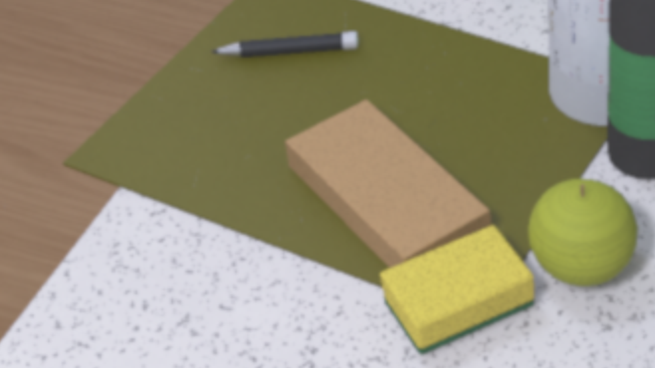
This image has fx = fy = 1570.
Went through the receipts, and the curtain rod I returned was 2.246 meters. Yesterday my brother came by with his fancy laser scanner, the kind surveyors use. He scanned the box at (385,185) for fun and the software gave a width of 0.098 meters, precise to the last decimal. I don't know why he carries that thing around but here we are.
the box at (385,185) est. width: 0.098 meters.
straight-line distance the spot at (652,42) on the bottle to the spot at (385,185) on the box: 0.271 meters.
